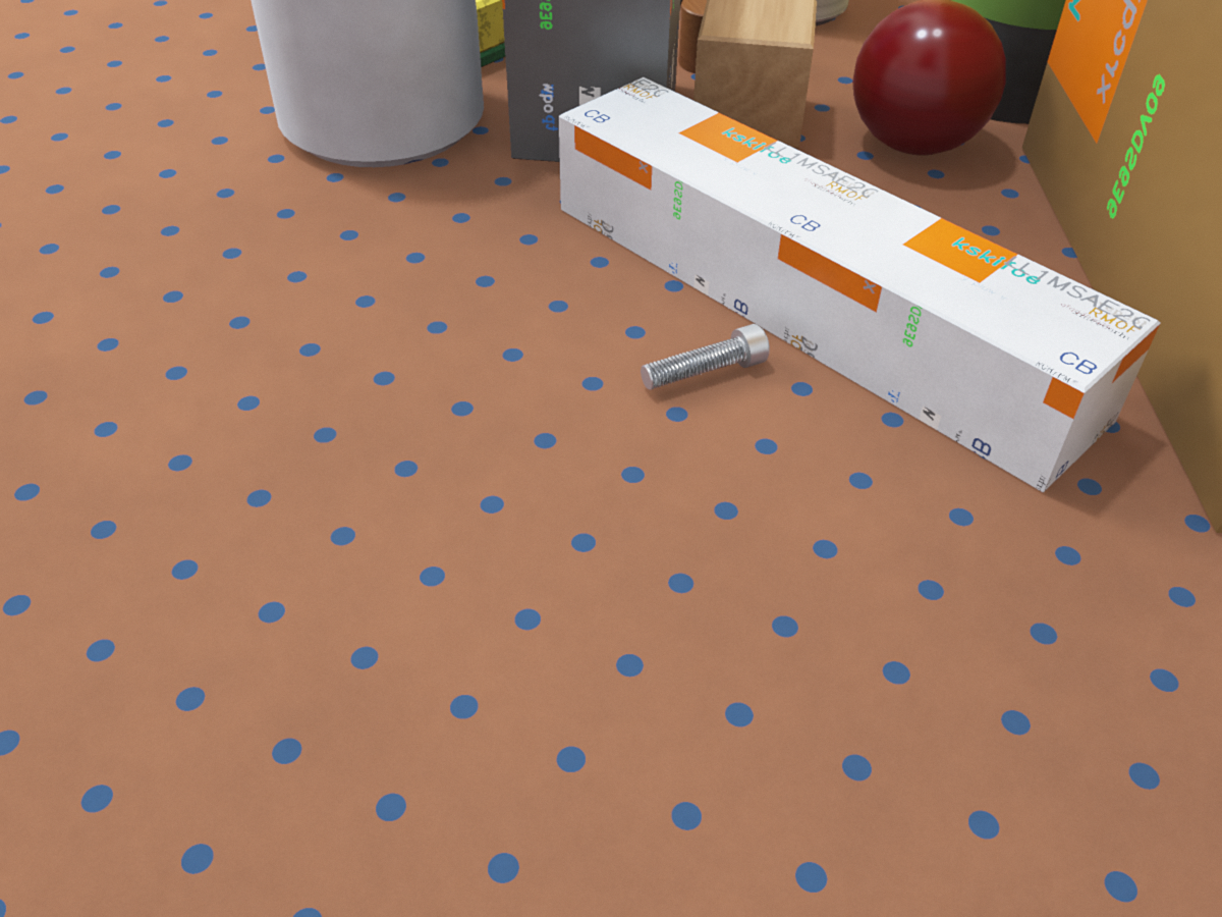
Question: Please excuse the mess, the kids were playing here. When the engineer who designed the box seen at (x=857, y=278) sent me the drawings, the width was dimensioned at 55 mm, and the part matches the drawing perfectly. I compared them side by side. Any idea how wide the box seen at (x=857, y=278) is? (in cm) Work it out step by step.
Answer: Physical span = 5.5 cm (from the question)
There's nothing to calculate: the width is 5.5 cm.
